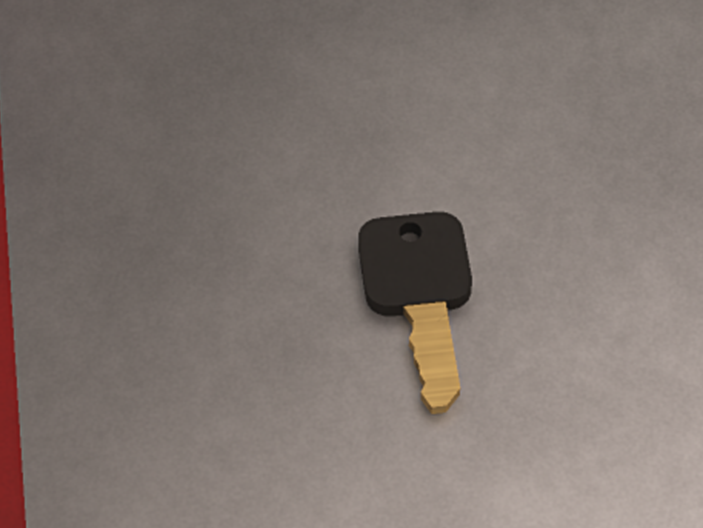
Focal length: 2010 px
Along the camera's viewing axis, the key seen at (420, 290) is 34 centimeters out.
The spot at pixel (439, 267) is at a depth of 34.2 centimeters.
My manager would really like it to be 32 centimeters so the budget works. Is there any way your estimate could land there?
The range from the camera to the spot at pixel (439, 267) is 34.2 centimeters.
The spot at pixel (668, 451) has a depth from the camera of 32.6 centimeters.
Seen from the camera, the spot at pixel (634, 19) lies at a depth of 37.7 centimeters.
